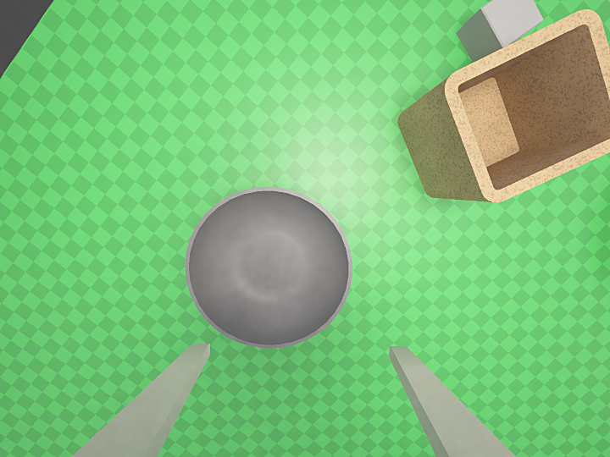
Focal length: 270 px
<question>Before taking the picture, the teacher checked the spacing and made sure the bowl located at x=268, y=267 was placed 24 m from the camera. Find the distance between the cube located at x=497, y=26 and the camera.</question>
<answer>19 centimetres</answer>
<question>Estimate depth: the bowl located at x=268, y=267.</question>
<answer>Roughly 24 centimetres. The 24 m figure must have the wrong number or unit.</answer>
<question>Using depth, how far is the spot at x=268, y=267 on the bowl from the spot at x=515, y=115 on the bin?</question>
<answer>24 centimetres</answer>
